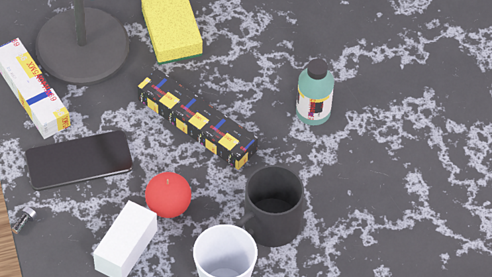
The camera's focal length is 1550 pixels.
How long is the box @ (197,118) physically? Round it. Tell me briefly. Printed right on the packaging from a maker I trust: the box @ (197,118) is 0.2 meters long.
0.2 meters.
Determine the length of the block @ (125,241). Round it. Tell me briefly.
0.1 meters end to end.
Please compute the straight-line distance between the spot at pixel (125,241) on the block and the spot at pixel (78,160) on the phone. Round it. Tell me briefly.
I get 0.2 meters.
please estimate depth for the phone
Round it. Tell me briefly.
That's 2.3 meters.
